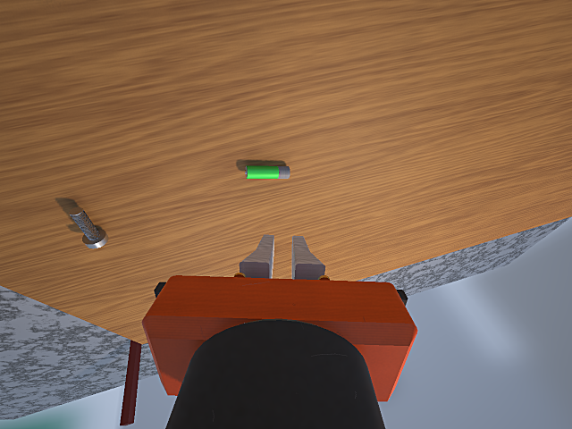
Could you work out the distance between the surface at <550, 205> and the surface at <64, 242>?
The direct distance between the surface at <550, 205> and the surface at <64, 242> works out to 97.1cm.

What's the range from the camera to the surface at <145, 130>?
The camera sees the surface at <145, 130> at a depth of 21.7cm.

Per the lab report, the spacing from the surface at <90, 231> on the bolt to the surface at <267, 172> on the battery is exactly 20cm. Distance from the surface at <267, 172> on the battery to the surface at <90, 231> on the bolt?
The Euclidean distance from the surface at <90, 231> on the bolt to the surface at <267, 172> on the battery measures 20cm.

